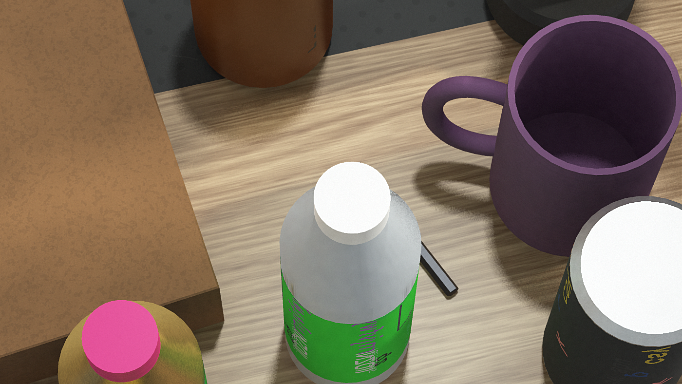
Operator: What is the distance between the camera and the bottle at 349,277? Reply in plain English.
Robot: The bottle at 349,277 sits 81.3 cm from the camera.
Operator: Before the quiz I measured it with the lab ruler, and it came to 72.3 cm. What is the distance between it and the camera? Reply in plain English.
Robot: The depth at the bottle at 349,277 is 72.3 cm.
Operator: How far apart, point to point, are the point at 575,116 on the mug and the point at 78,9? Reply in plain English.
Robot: The direct distance between the point at 575,116 on the mug and the point at 78,9 works out to 21.9 cm.
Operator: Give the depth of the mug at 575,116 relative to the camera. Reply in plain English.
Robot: Measured from the camera, the mug at 575,116 is 87.7 cm away.
